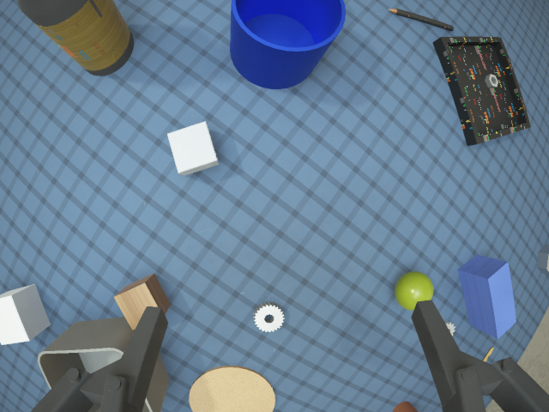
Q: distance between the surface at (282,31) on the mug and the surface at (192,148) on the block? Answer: About 14.7cm
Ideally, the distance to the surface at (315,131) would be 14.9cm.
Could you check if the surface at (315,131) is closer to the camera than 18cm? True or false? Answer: False
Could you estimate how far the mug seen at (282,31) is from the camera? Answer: About 26.5cm
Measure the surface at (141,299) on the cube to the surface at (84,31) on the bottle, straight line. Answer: About 21.2cm
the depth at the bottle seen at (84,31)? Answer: About 17cm
